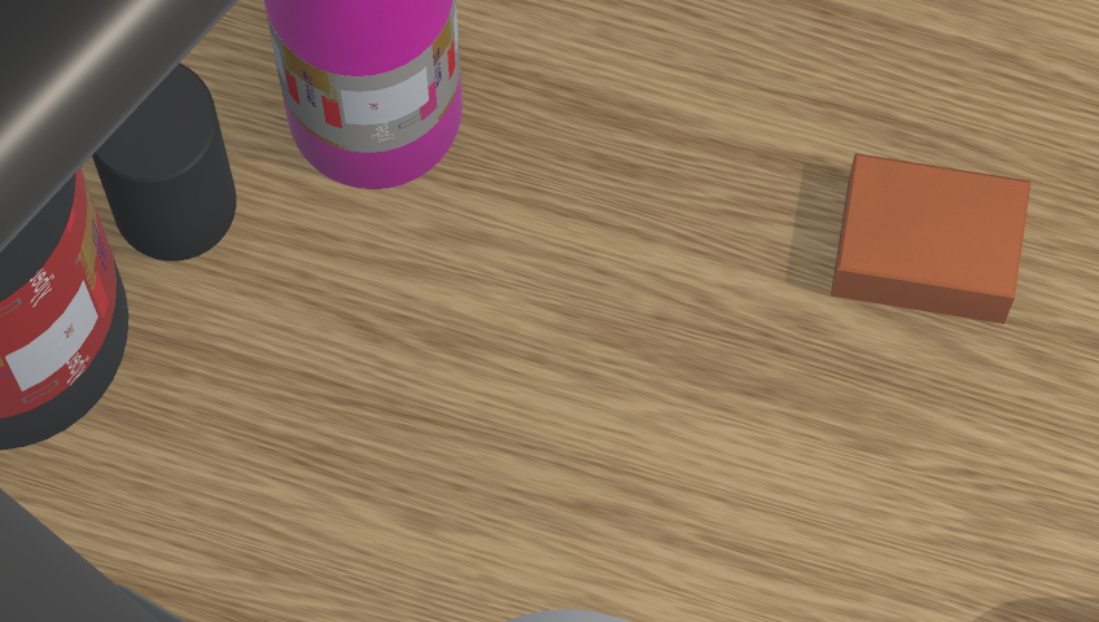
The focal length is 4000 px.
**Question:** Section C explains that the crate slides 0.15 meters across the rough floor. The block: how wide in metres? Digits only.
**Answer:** 0.06

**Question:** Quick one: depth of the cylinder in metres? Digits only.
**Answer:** 1.26

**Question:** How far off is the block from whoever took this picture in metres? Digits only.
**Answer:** 1.31

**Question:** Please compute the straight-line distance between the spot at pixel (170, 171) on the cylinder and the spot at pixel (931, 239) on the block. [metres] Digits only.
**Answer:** 0.25

